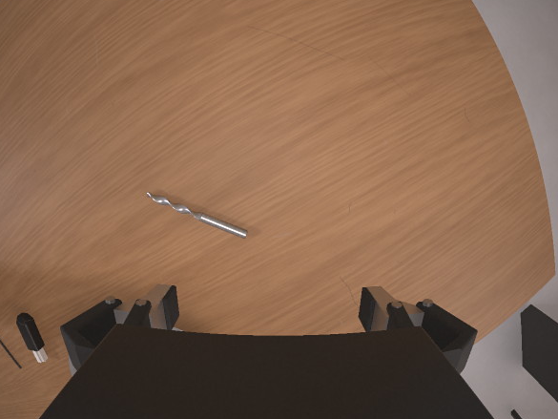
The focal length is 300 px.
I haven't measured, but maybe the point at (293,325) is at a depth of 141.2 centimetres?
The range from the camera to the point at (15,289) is 18.9 centimetres.
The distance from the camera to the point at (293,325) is 19.8 centimetres.
